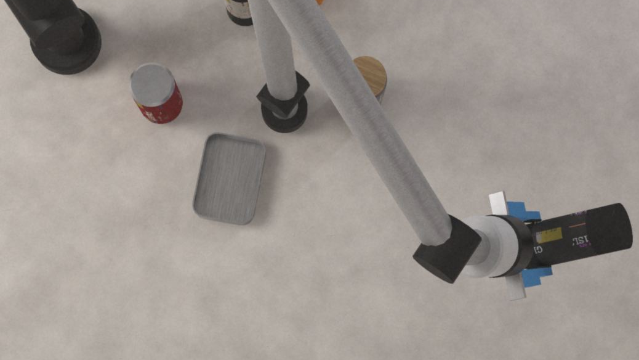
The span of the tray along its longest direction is 0.14 metres.
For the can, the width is 0.06 metres.
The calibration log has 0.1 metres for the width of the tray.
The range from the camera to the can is 1.72 metres.
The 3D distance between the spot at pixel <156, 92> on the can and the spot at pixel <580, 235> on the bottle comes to 0.67 metres.
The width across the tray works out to 0.1 metres.
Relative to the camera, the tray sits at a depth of 1.83 metres.
